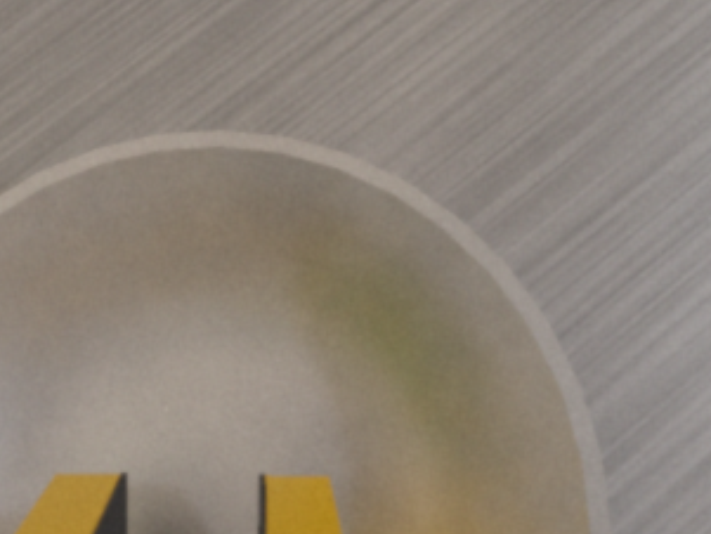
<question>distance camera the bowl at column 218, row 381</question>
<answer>~16.6 centimeters.</answer>
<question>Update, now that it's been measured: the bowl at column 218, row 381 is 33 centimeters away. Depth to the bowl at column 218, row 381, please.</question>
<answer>33 centimeters.</answer>
